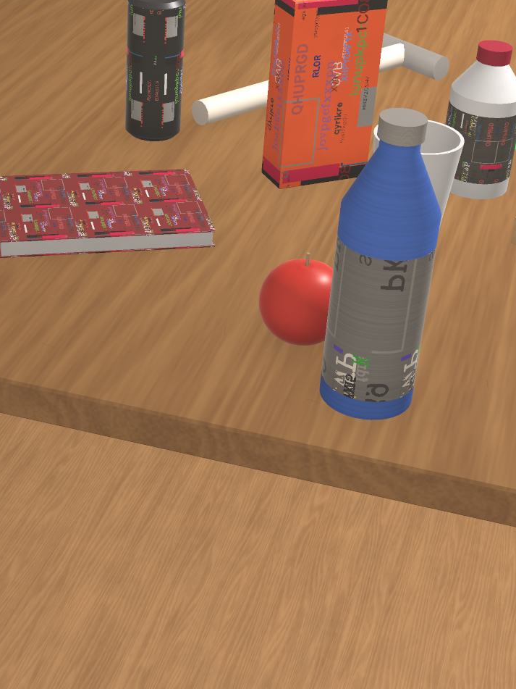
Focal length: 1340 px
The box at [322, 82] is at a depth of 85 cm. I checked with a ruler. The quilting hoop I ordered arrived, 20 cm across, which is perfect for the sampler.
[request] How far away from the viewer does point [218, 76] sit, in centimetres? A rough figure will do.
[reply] 104 cm
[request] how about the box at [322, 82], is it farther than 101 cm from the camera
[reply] Nope
